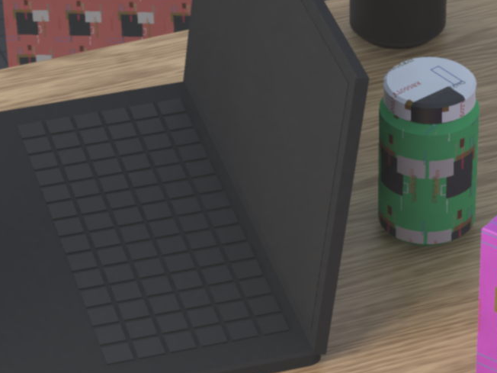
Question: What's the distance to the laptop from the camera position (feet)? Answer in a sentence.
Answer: The laptop sits about 5.5 ft away.

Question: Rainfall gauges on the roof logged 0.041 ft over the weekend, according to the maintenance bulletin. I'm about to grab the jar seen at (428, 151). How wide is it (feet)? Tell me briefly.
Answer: Close to 0.2 ft.

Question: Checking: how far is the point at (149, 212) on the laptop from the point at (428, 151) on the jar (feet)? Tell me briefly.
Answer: Roughly 0.6 ft.

